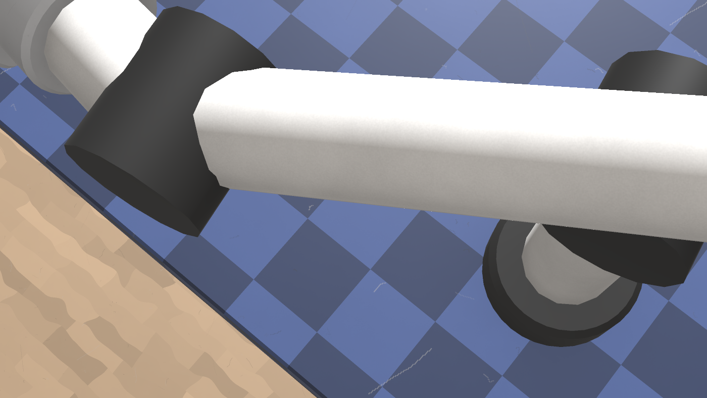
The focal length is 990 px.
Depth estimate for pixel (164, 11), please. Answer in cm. Approximately 43.4 centimeters
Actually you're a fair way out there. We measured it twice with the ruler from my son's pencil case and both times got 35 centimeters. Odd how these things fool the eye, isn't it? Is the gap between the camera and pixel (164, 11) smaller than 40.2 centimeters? Yes
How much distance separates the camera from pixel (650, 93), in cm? Approximately 29.4 centimeters
